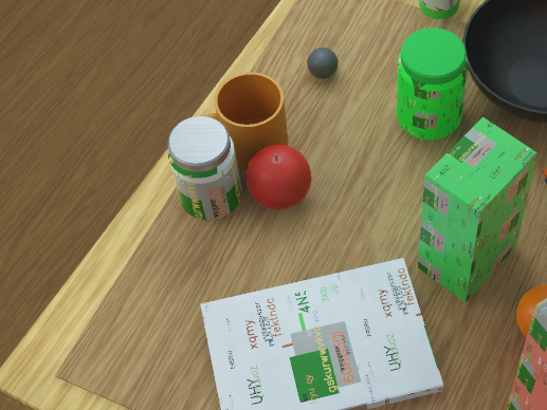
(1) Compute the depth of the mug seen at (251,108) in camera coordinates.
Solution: approx. 1227 mm
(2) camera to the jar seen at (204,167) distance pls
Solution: approx. 1088 mm
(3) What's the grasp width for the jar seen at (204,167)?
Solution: approx. 65 mm
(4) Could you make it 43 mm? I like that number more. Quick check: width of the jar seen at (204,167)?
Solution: approx. 65 mm
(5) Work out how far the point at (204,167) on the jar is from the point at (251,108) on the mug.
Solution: approx. 159 mm
